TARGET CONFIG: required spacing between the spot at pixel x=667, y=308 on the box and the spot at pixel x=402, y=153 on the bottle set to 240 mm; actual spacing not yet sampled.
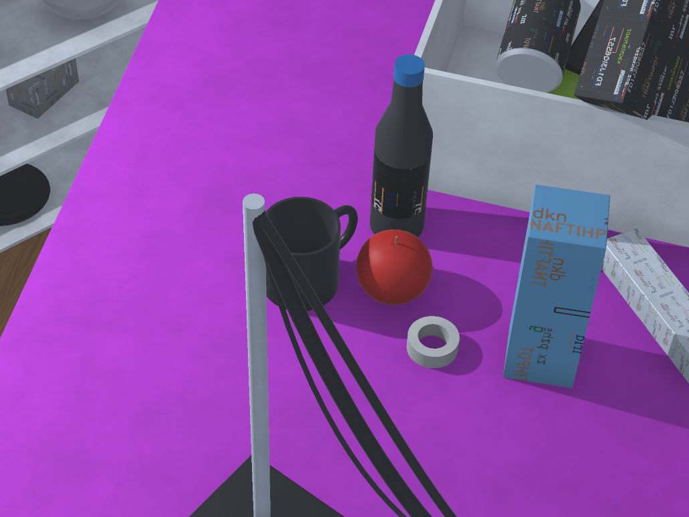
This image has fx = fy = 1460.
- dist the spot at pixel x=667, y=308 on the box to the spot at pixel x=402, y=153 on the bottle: 315 mm
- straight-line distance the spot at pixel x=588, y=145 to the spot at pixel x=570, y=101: 59 mm
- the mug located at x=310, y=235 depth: 1551 mm
